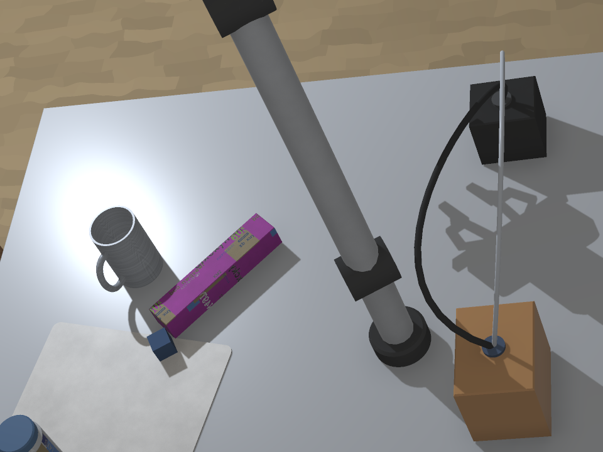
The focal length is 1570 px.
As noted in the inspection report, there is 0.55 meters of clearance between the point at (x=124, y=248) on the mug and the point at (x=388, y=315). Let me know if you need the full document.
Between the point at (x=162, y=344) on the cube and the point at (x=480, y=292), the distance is 0.57 meters.
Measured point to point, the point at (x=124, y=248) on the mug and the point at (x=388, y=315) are 0.55 meters apart.
